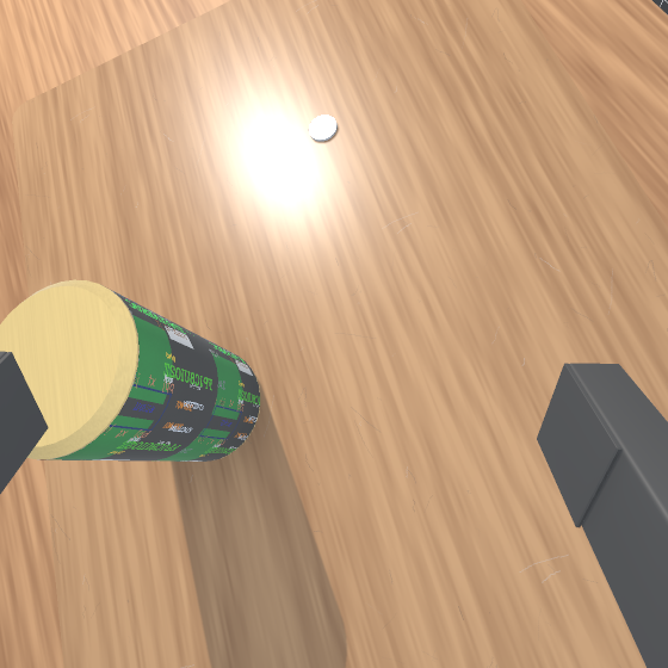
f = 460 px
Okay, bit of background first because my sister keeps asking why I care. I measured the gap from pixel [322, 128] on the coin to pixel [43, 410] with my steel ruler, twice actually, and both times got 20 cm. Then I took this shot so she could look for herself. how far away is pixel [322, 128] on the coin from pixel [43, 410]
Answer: Based on your figure, 20 cm.
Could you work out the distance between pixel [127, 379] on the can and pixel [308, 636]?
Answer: Straight line: 14 cm.
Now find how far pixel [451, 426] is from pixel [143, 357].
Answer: 13 cm
